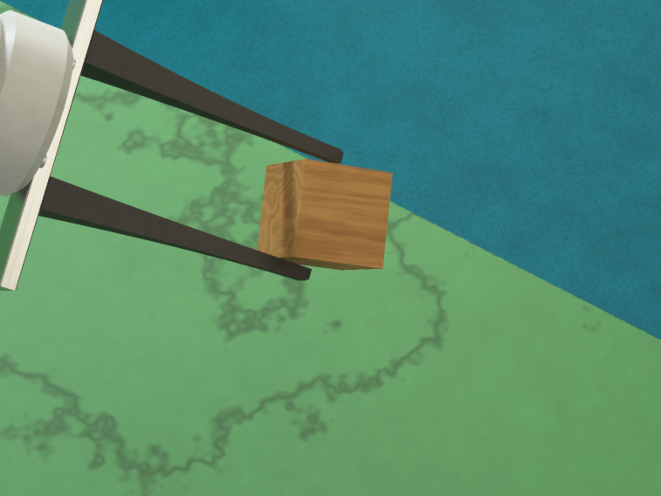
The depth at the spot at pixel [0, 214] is 843 millimeters.
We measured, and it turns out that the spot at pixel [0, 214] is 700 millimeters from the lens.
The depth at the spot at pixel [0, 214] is 700 millimeters.
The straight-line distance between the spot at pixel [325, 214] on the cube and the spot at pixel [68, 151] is 243 millimeters.
